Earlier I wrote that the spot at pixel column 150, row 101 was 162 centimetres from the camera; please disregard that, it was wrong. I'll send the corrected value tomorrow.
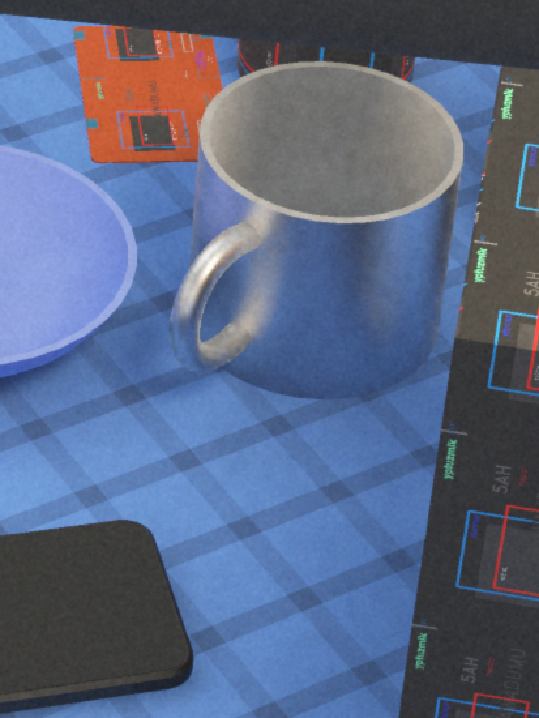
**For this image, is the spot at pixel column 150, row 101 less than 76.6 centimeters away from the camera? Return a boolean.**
False

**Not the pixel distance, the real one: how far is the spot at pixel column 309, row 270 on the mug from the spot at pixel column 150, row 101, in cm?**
18 centimeters

